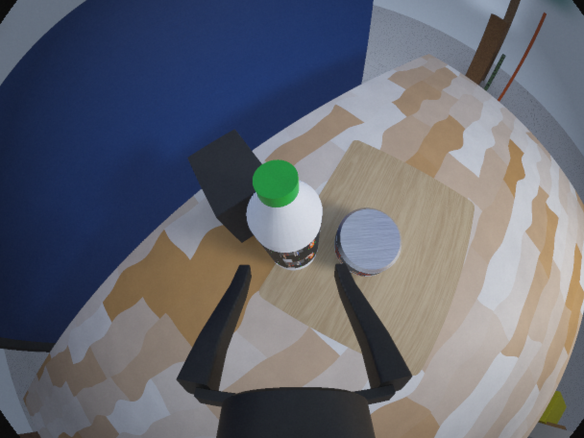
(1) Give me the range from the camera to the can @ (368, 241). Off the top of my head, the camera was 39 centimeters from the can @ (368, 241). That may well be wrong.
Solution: 25 centimeters
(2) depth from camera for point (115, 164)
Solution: 41 centimeters
